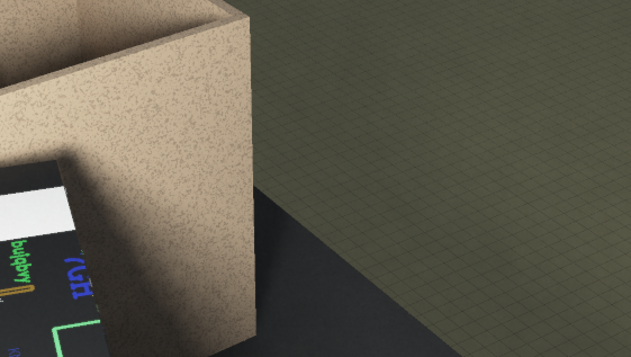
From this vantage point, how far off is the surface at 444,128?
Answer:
I'd say 2506 mm.
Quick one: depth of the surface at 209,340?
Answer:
Somewhere near 871 mm.
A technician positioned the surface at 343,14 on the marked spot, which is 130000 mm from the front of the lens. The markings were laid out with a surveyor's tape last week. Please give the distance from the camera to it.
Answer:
That 130000 mm doesn't fit this picture. I'd estimate 2900 mm.
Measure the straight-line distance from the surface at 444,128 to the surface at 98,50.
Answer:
Just about 1614 mm.
